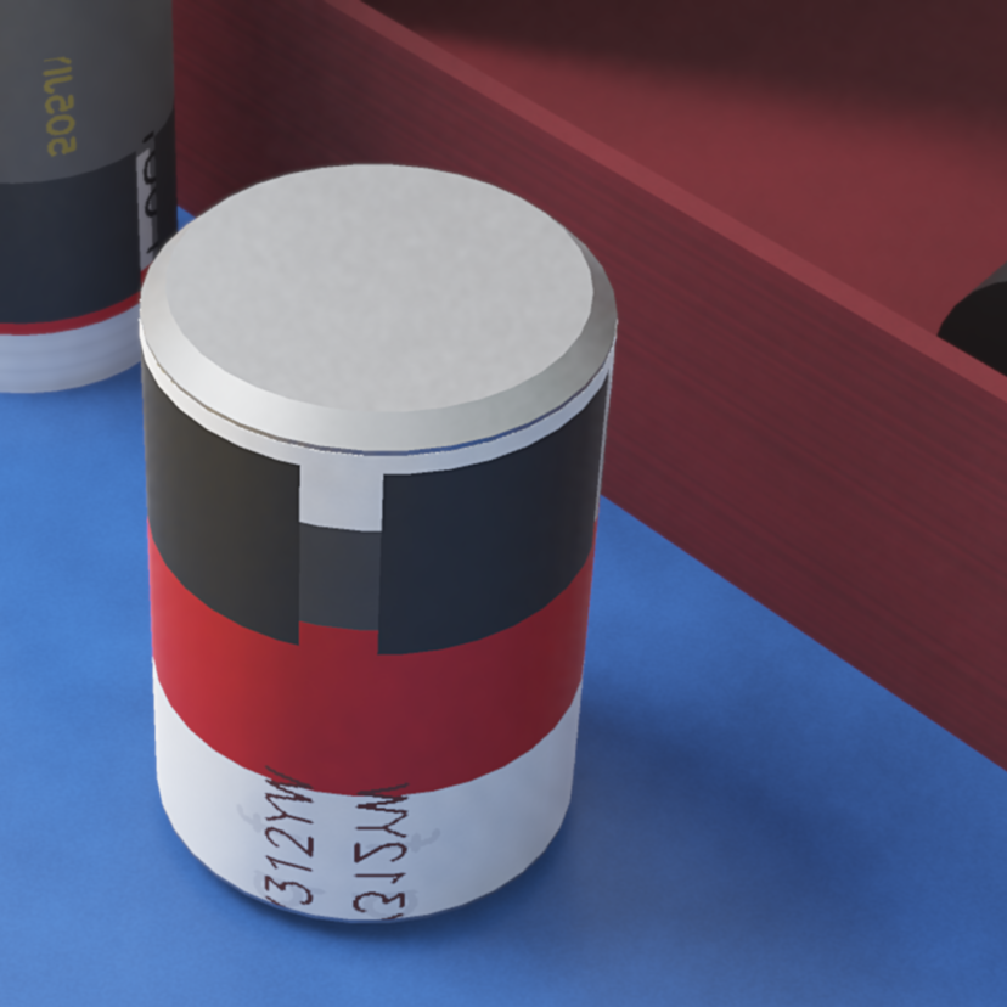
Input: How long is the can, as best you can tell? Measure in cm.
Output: 12.6
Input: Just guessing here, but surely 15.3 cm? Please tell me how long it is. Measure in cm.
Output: 12.6
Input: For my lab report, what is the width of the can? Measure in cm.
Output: 7.2
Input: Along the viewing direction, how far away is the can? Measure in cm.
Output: 41.7
